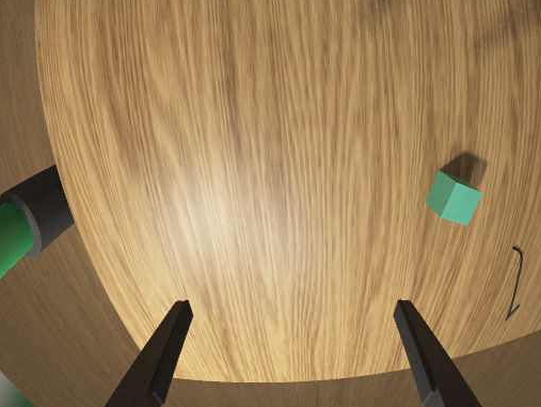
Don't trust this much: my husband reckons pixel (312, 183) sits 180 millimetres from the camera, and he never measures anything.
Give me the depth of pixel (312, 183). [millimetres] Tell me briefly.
Estimated at 230 millimetres.
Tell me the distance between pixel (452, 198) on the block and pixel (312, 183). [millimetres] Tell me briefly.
Close to 117 millimetres.
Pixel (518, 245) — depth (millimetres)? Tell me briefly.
Somewhere near 241 millimetres.
